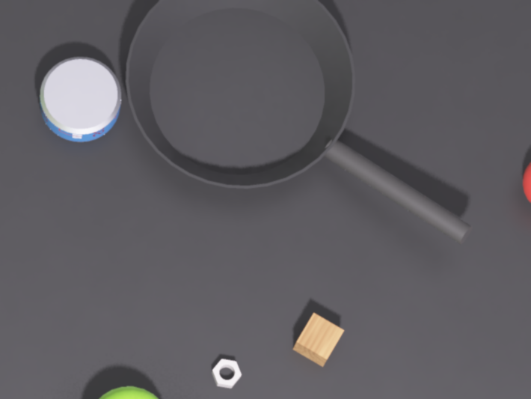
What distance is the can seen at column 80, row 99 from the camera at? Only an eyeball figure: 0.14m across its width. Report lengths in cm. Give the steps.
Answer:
True size ≈ 8.4 cm
Edge pixels: (40, 99), (120, 99)
Size in pixels = 120 - 40 = 80 px
Focal length ≈ 2420 px
Depth = focal length * true size / size in pixels = 2420 * 8.4 / 80 = 254.1 cm
